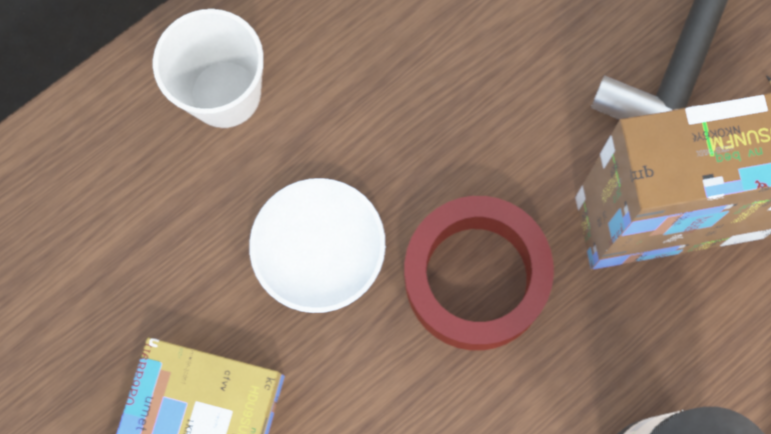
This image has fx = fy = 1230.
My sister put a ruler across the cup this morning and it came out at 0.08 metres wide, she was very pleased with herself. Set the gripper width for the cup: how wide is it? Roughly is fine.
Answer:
0.08 metres
